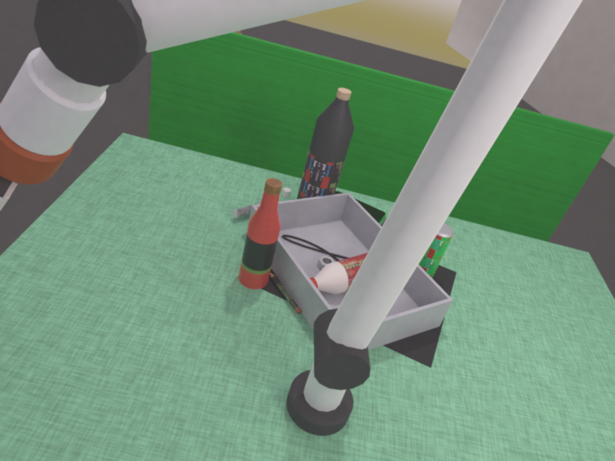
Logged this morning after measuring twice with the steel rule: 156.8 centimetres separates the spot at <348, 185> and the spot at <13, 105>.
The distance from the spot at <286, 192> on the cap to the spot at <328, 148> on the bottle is 24.1 centimetres.
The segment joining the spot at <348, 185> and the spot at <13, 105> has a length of 156.8 centimetres.
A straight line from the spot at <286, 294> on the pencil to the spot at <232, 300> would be 13.2 centimetres long.
